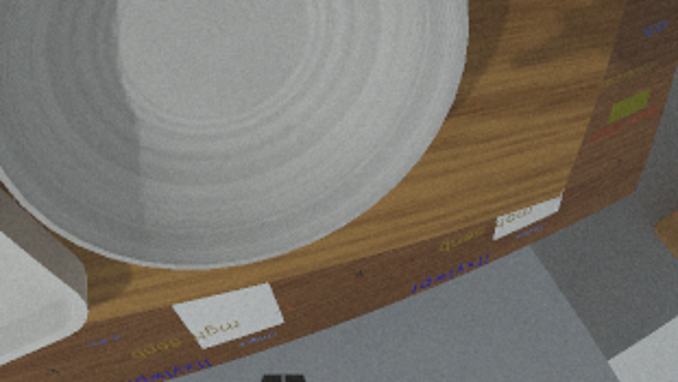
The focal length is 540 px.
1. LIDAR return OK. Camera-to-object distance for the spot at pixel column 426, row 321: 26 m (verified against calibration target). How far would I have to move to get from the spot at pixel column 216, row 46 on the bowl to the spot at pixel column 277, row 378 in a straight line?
5.3in
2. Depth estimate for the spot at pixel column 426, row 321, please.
Roughly 26.1in. The 26 m figure must have the wrong number or unit.
